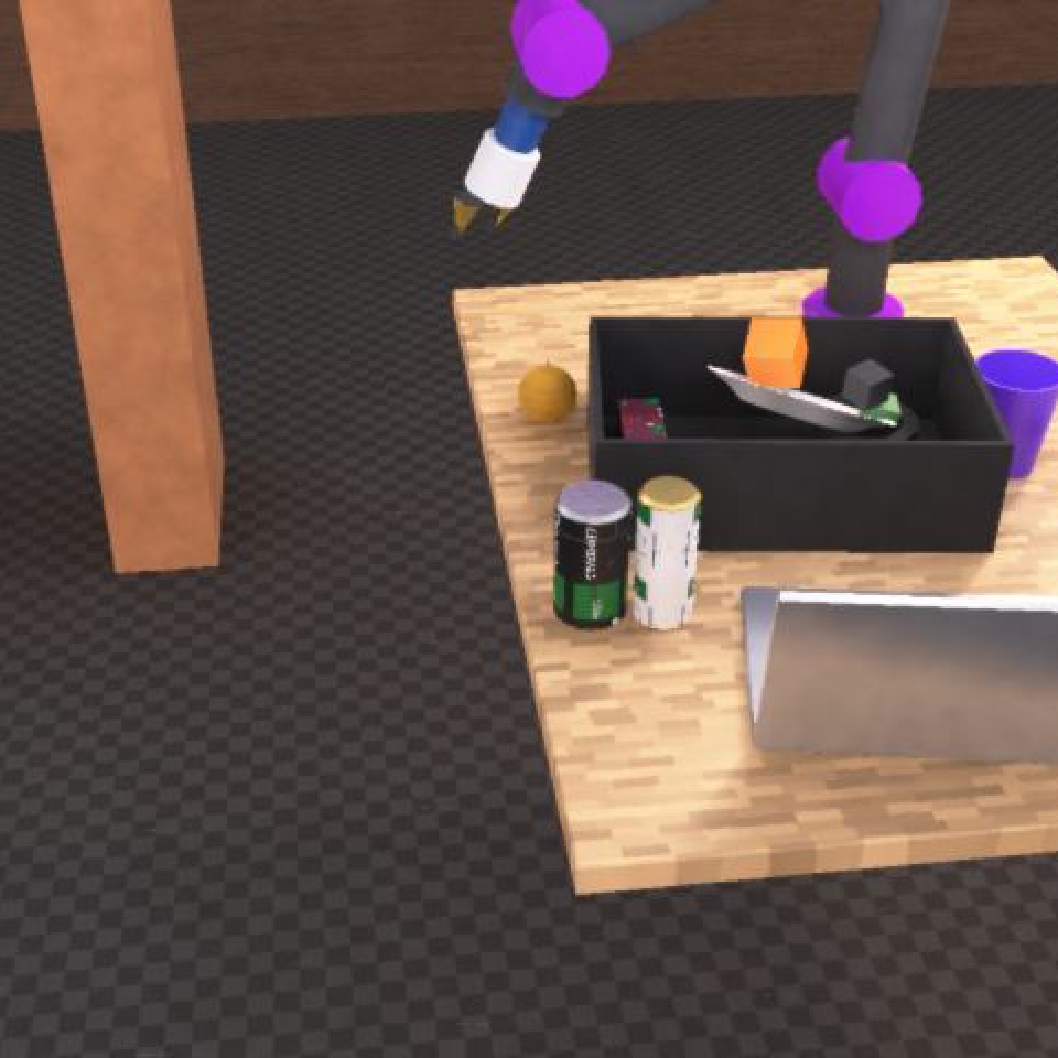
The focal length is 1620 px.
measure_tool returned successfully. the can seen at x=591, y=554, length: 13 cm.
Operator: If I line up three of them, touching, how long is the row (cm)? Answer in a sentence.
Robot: That would be 39 cm.
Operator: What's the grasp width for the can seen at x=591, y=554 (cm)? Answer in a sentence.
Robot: The physical width of the can seen at x=591, y=554 comes out to 6 cm.
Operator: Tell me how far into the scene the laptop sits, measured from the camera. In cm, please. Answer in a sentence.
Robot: Relative to the camera, the laptop sits at a depth of 119 cm.
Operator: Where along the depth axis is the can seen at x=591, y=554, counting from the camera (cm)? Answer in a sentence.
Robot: The scene depth at the can seen at x=591, y=554 is 137 cm.
